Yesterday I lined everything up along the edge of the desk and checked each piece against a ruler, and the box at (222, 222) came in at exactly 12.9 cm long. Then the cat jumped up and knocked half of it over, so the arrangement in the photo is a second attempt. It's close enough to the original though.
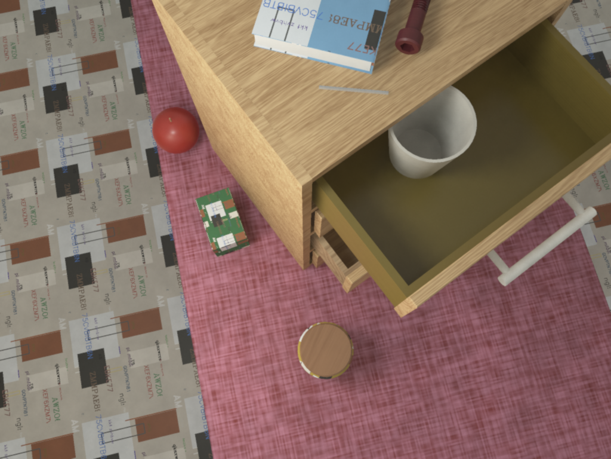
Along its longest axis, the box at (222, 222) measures 12.9 cm.
